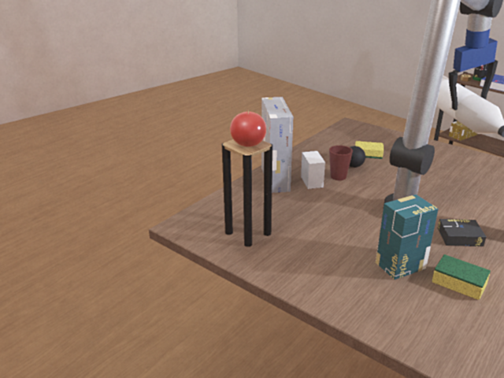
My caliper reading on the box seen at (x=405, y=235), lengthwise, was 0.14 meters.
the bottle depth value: 1.09 meters
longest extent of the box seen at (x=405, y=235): 0.14 meters
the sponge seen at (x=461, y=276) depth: 0.8 meters
